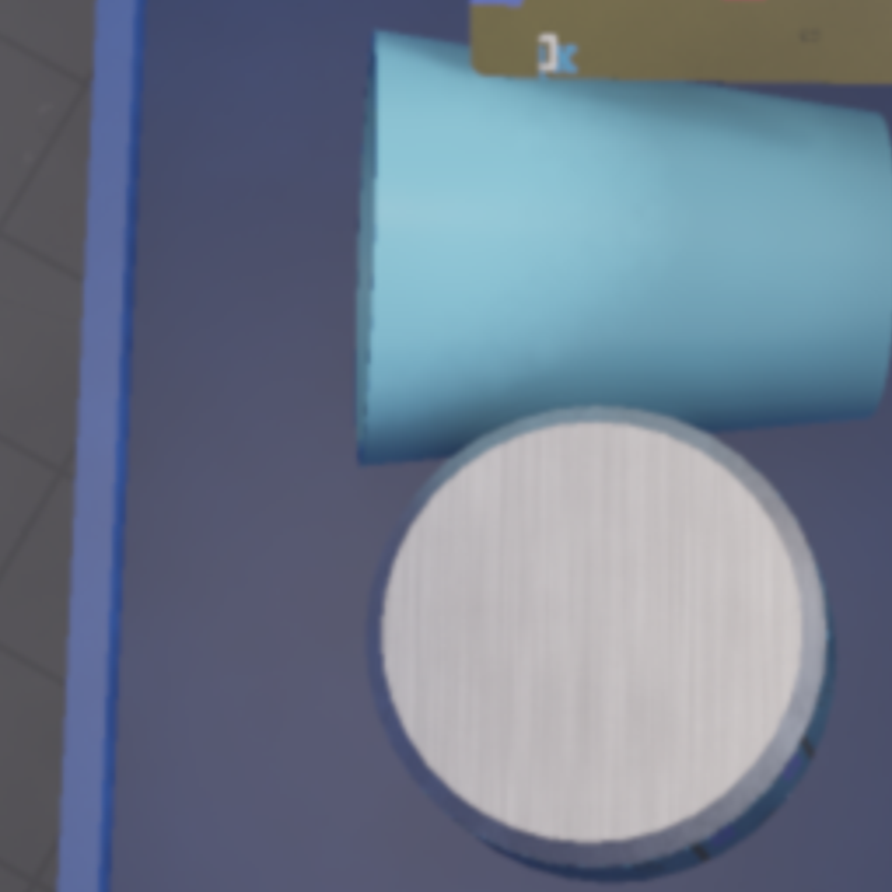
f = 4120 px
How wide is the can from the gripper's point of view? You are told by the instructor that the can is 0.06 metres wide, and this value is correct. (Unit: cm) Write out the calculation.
Real size ~ 6.0 cm (given)
Answer: 6.0 cm
